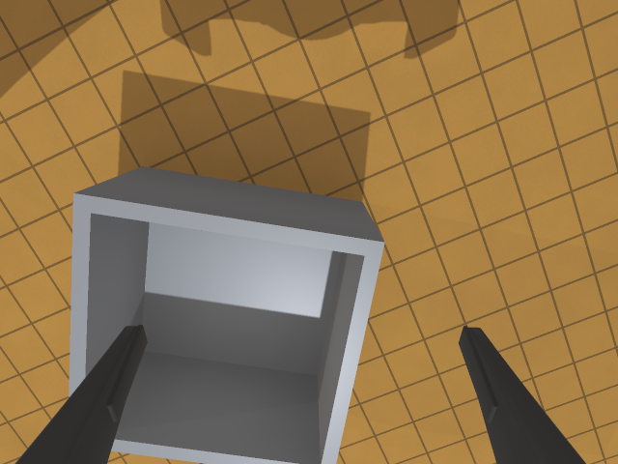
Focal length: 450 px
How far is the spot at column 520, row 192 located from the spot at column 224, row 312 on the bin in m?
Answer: 0.163 m
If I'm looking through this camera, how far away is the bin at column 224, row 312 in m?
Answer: 0.239 m
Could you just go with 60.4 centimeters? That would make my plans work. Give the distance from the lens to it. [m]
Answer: 0.239 m
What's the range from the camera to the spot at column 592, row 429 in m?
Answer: 0.264 m
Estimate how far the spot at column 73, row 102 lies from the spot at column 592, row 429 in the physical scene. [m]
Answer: 0.331 m
